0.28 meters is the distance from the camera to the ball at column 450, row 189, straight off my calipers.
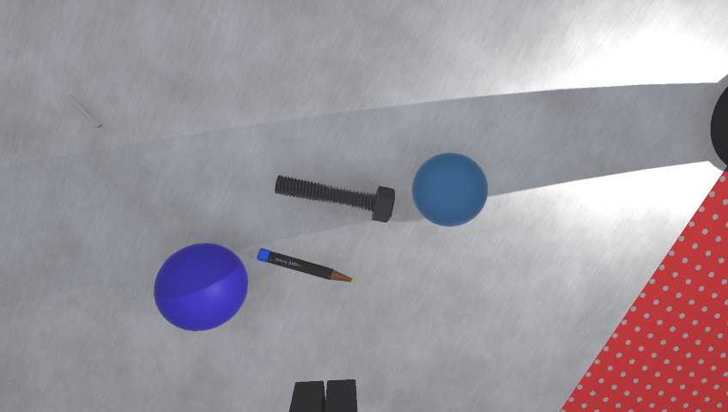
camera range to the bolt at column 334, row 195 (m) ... 0.322
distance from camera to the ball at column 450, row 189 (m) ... 0.28
